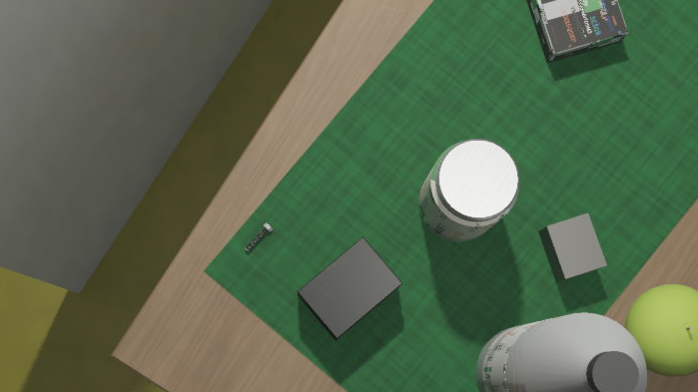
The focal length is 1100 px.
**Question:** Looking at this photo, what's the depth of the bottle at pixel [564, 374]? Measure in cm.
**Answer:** 74.5

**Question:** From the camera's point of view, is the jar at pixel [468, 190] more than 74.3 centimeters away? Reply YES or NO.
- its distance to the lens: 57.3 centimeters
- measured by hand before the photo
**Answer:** NO

